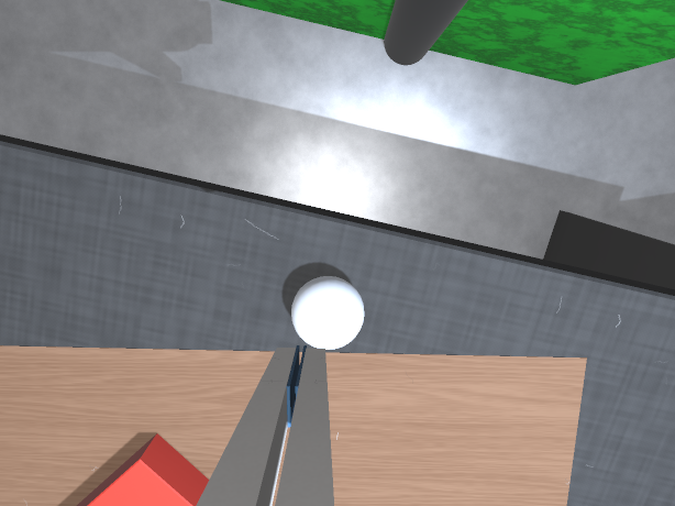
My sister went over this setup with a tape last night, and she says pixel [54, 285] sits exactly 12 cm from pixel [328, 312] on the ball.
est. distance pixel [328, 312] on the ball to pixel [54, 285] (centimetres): 12
